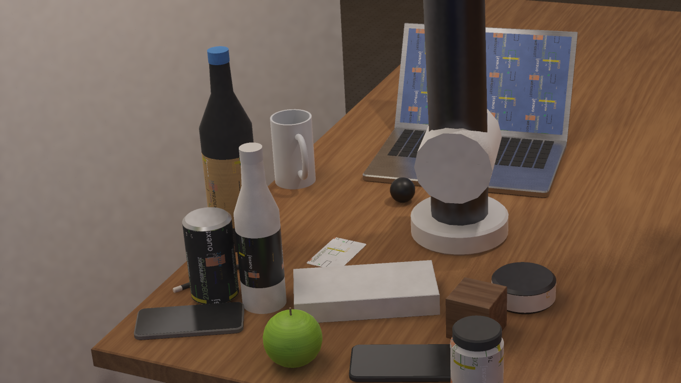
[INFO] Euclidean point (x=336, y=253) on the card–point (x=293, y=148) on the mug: 24 centimeters
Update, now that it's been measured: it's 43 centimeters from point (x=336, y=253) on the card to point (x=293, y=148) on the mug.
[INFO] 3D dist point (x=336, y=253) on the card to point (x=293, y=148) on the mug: 43 centimeters
